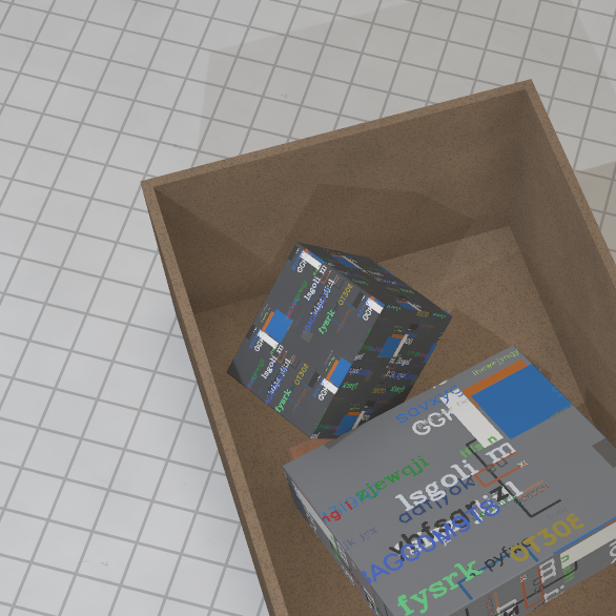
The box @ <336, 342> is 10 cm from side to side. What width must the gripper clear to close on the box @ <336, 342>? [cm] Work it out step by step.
True size ≈ 10.0 cm (given)
No estimate is needed, so the answer is 10.0 cm.
